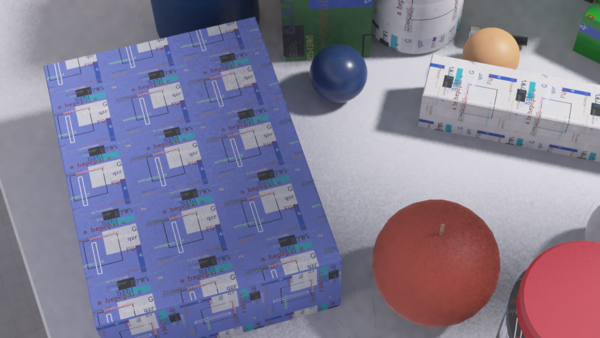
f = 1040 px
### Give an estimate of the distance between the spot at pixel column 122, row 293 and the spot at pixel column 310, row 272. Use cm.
about 11.5 centimetres

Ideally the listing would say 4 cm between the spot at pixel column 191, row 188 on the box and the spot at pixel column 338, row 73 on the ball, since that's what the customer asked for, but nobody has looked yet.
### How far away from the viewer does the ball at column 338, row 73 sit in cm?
about 75.1 centimetres

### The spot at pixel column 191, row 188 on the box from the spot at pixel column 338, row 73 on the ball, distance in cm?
about 15.3 centimetres

